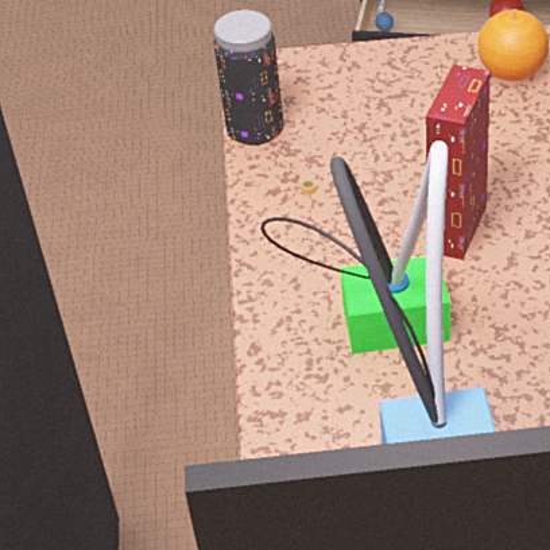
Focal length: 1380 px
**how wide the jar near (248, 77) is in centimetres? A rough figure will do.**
roughly 6 cm

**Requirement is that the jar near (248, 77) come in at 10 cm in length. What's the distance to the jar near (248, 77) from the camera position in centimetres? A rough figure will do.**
Looks like 147 cm.

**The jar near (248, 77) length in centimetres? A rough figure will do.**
That's around 15 cm.

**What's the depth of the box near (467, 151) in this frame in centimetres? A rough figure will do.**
The depth is 132 cm.

